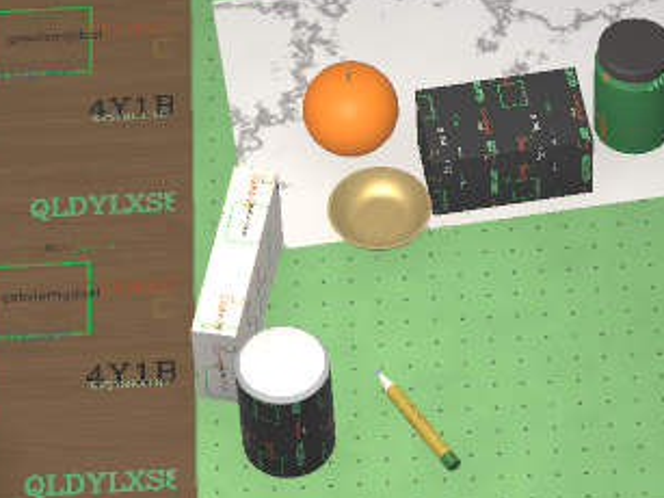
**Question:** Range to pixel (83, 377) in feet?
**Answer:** 14.1

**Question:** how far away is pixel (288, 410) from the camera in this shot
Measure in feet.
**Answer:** 10

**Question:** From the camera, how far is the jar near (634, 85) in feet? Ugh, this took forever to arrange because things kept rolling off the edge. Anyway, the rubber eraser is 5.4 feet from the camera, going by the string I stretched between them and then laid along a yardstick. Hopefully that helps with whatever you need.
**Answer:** 10.6

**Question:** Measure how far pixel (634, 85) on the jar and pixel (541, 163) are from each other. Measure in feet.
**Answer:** 0.3

